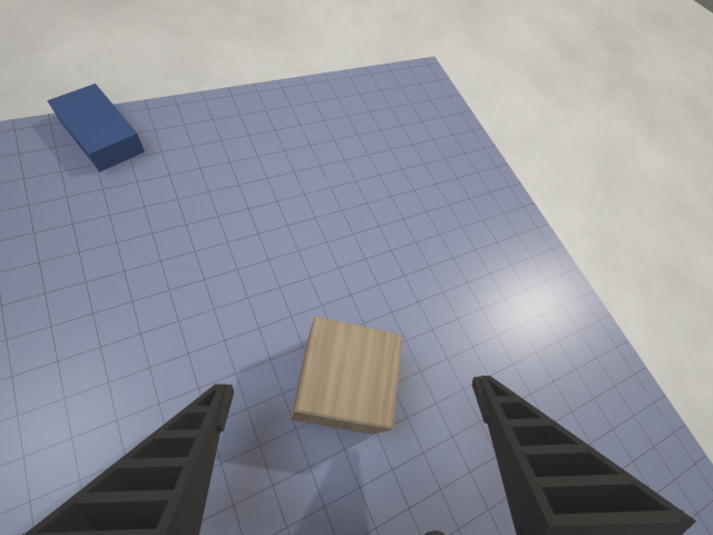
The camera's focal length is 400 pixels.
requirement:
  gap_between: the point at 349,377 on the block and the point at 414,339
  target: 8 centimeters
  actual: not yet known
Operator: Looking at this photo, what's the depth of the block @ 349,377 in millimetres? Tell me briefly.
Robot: Approximately 157mm.
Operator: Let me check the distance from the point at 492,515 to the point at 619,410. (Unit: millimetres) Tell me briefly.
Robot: The distance is about 94mm.
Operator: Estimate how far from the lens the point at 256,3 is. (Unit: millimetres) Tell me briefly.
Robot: Maybe 302mm.
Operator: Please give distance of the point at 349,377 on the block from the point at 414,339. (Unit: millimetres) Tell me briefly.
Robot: About 63mm apart.
